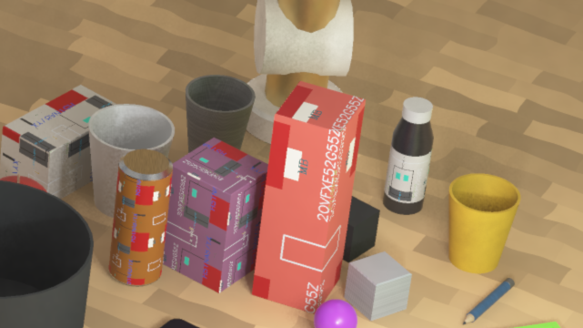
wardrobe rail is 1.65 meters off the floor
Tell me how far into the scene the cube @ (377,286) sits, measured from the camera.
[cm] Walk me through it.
Real span ~ 7.2 cm
Edge pixels: (344, 297), (411, 274)
Span in the image = sqrt((411 - 344)**2 + (297 - 274)**2) = 71 px
Focal length ~ 3520 px
Depth = focal length * real span / span in the image = 3520 * 7.2 / 71 = 357.0 cm
